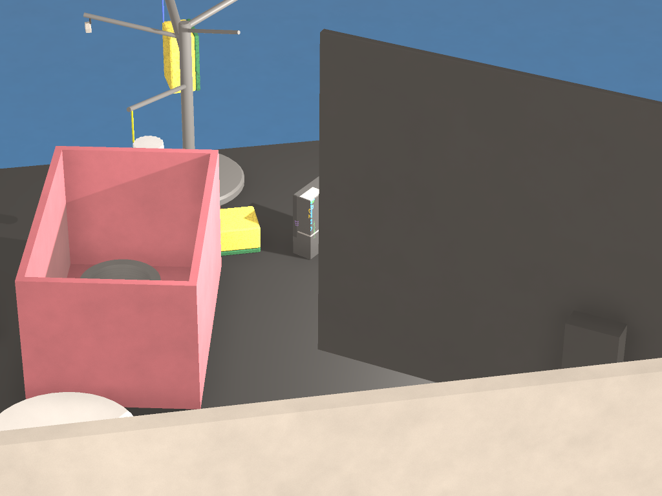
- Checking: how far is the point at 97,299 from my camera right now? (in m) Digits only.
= 2.2
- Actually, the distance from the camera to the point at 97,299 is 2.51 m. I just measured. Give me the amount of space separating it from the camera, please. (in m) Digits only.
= 2.51
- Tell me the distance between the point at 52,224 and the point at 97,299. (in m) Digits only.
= 0.24
